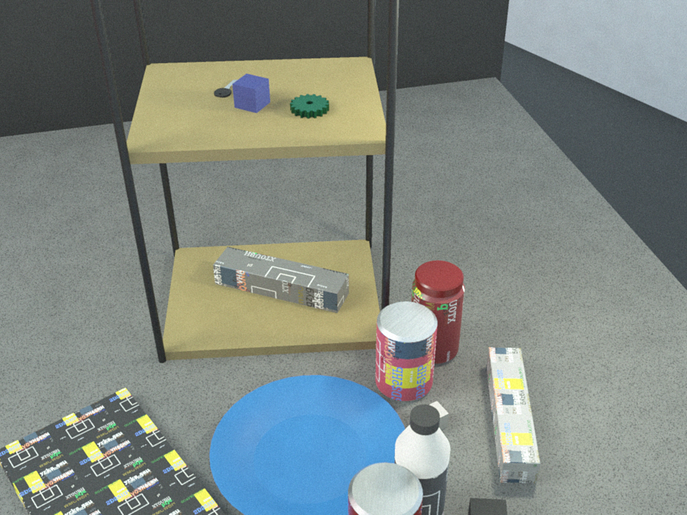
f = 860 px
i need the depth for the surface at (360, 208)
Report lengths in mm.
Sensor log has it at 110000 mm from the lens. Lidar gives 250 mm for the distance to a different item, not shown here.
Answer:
Roughly 1439 mm. The 110000 mm figure must have the wrong number or unit.
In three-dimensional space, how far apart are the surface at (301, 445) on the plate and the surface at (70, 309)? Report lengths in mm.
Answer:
426 mm
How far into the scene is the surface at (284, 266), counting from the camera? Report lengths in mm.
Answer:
1233 mm
